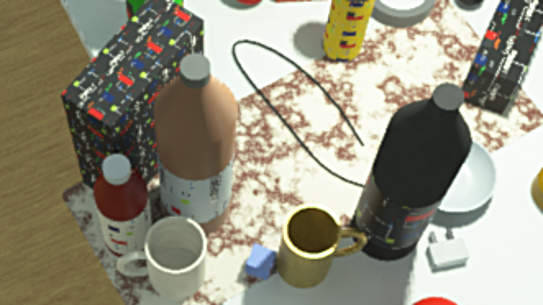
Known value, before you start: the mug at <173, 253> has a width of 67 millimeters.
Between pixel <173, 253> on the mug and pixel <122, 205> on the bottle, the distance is 113 millimeters.
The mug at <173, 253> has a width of 67 millimeters.
